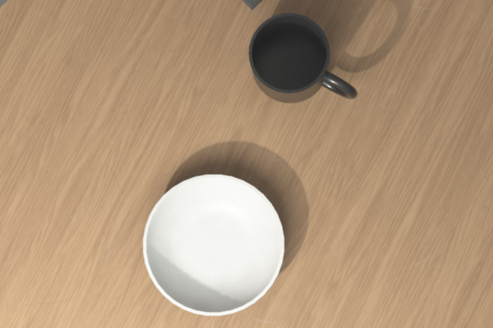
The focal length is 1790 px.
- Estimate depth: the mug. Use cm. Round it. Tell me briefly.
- 180 centimeters or so.
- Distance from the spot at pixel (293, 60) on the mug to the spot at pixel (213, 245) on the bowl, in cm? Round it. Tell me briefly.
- 20 centimeters or so.
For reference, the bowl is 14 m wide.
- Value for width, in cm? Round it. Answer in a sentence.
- Roughly 14 centimeters. The 14 m figure must have the wrong number or unit.
